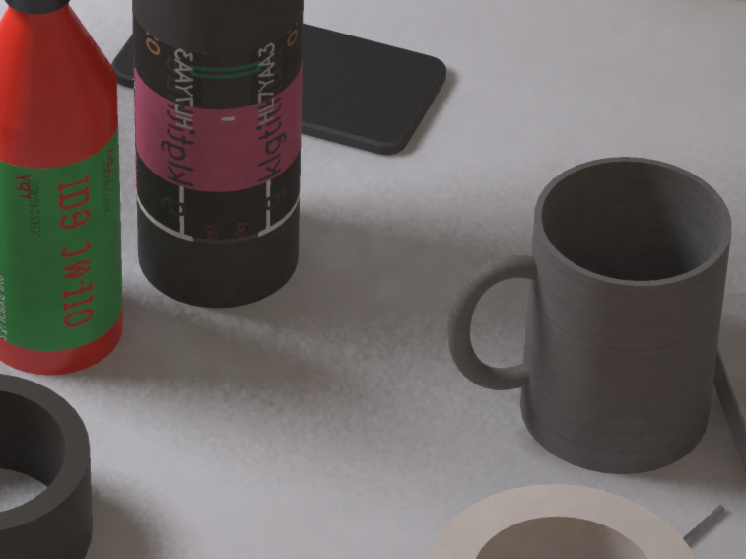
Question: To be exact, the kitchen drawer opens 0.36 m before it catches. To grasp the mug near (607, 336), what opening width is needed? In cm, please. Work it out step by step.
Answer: Distance from the camera ~ 151.7 cm
Endpoints: (456, 294), (719, 327)
Size in the image = sqrt((719 - 456)**2 + (327 - 294)**2) = 265 px
Focal length ~ 3520 px
Physical size = distance from the camera * size in the image / focal length = 151.7 * 265 / 3520 = 11.4 cm
